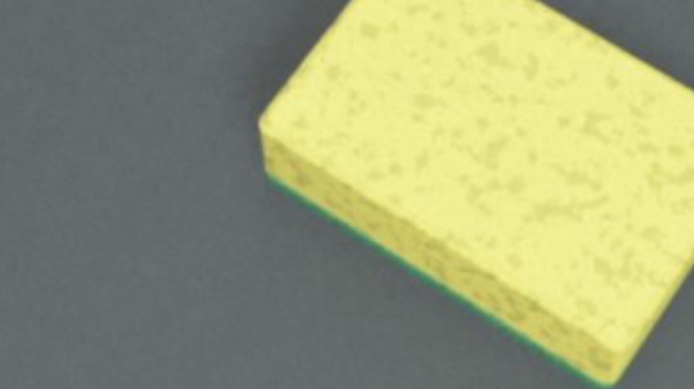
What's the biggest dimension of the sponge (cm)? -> about 10.2 cm
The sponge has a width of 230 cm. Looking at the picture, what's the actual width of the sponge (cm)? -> I think there's been a mix-up: it looks like 7.2 cm, not 230 cm.
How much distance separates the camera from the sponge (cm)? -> about 43.8 cm
